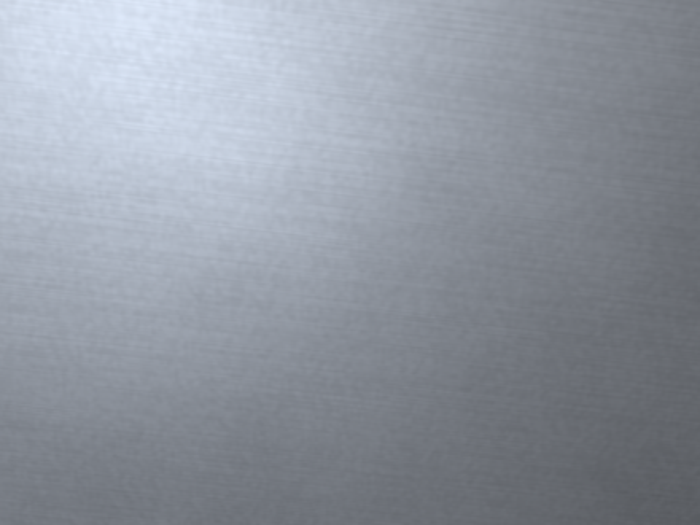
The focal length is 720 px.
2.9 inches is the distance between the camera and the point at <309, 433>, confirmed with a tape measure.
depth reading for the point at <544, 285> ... 2.7 inches.
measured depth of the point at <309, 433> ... 2.9 inches.
